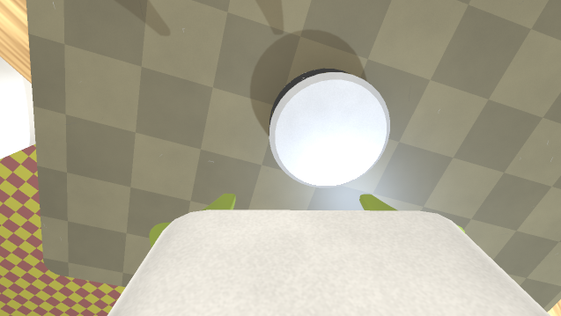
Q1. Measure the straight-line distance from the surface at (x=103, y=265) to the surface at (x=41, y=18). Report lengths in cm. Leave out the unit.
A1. 22.2

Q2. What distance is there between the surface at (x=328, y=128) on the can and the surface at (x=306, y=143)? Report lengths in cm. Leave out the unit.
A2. 1.9

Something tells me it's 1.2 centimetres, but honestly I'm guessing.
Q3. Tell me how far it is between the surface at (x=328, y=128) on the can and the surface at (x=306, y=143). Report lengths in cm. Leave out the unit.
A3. 1.9

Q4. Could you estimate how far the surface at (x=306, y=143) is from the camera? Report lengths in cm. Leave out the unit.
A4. 18.4

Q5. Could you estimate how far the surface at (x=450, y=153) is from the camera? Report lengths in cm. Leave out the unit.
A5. 22.9

